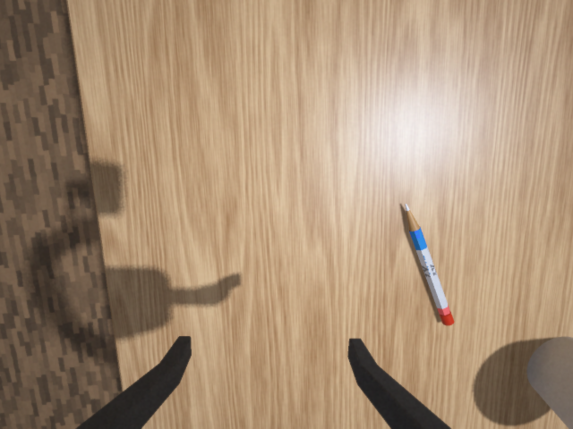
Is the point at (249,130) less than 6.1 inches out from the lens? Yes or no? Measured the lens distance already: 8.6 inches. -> No.
